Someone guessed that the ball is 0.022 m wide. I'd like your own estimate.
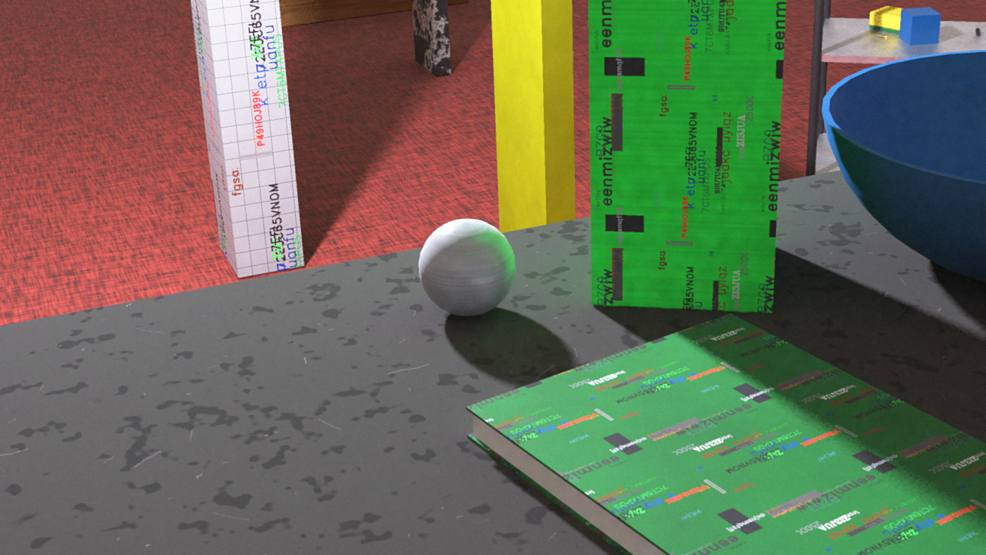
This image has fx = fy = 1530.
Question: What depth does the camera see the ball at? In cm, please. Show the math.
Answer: True size ≈ 3.9 cm
Edge pixels: (419, 267), (515, 267)
Size in the image = 515 - 419 = 96 px
Distance from the camera = focal length · true size / size in the image = 1530 · 3.9 / 96 = 62.2 cm
